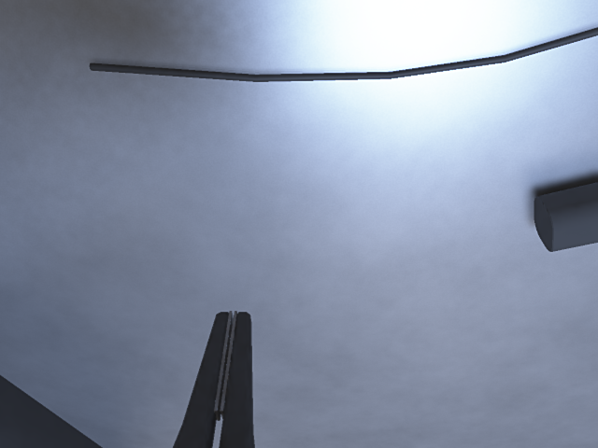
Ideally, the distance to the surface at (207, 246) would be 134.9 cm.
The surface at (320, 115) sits 21.6 cm from the camera.
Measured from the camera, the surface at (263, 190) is 24.8 cm away.
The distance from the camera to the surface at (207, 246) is 27.9 cm.
